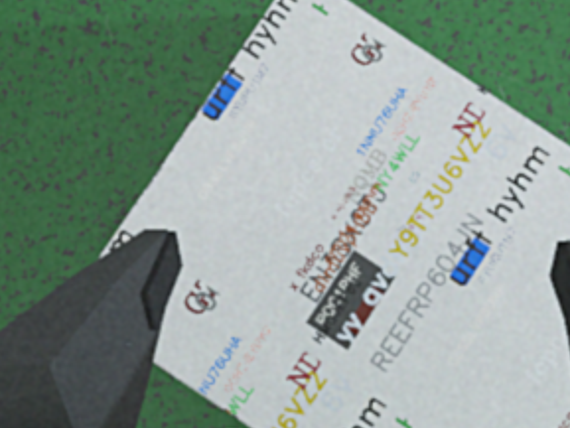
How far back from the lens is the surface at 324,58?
It's roughly 17.6 centimetres from the lens.
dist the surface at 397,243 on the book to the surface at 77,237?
Approximately 11.3 centimetres.
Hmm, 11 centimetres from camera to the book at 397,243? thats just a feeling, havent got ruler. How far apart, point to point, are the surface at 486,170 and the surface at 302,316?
I'd say 6.8 centimetres.
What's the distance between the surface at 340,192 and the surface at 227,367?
Roughly 5.9 centimetres.
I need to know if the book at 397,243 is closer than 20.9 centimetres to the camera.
Yes.
